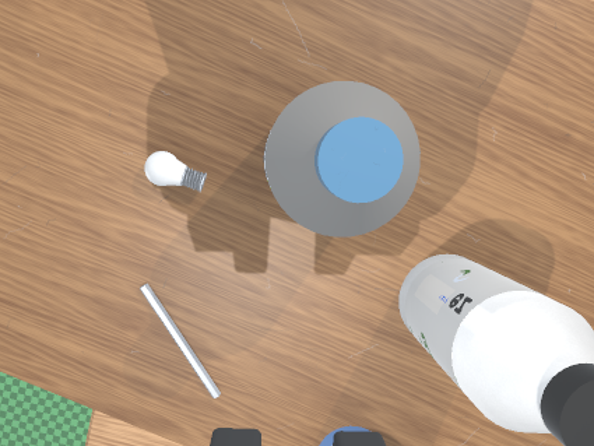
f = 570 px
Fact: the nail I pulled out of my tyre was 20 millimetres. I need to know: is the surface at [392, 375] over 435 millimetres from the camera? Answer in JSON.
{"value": false}
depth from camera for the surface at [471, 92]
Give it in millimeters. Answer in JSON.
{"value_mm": 338}
